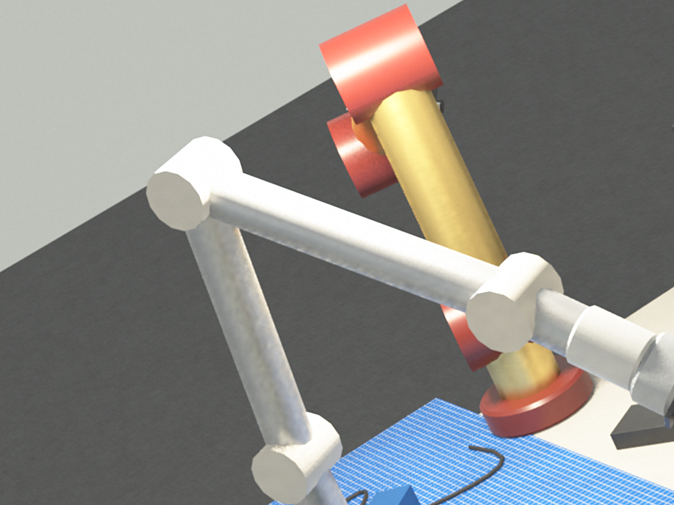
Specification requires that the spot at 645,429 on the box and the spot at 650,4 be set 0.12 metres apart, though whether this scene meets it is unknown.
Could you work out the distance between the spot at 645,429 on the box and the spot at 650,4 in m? 4.07 metres
